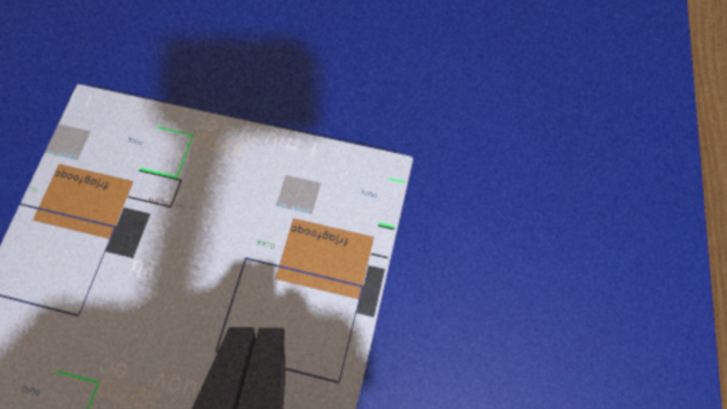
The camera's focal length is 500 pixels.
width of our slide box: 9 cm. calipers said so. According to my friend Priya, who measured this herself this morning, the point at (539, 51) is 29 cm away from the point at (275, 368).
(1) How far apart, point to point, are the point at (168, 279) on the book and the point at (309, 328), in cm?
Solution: 8
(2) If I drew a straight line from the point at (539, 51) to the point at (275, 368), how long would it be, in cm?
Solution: 29
